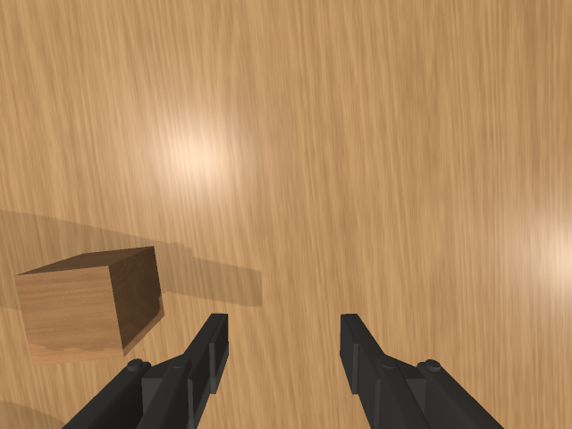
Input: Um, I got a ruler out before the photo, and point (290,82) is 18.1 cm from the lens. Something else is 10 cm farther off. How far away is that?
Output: 28.1 cm
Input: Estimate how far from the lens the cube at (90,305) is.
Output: around 14.6 cm
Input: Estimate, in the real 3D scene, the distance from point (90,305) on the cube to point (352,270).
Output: around 15.1 cm
